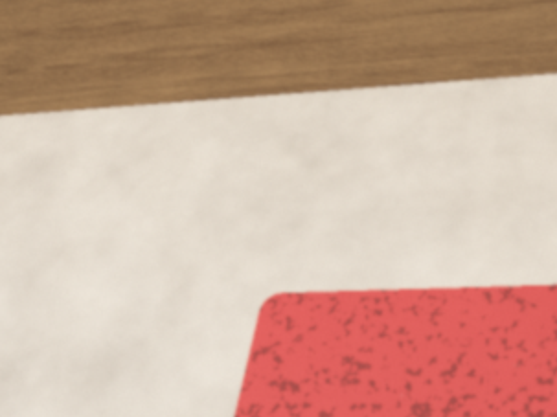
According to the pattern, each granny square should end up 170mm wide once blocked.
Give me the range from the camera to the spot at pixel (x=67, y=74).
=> 2074mm
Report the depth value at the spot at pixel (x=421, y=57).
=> 1759mm
